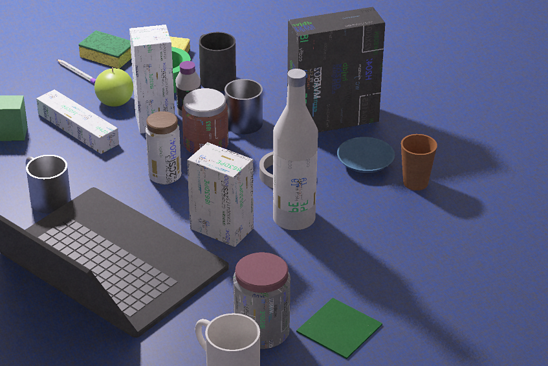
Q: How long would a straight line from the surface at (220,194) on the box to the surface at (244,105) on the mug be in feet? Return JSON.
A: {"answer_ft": 1.1}
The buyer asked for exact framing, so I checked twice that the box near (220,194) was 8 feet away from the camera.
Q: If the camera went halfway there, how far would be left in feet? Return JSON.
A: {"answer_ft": 4}
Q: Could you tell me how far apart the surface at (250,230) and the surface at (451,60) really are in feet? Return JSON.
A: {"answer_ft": 2.5}
